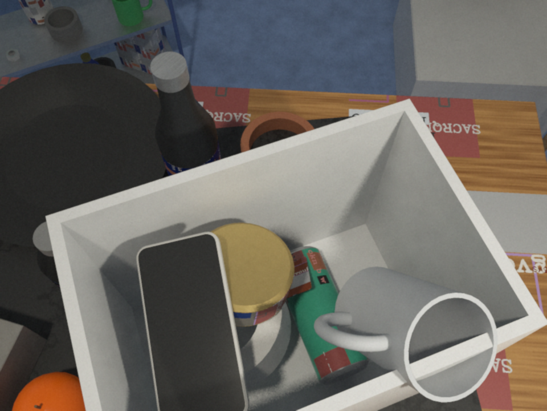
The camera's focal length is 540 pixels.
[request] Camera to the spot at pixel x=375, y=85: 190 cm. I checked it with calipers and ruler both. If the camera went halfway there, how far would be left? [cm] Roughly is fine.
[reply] 95 cm.
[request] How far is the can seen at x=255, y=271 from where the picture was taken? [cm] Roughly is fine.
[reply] ~44 cm.
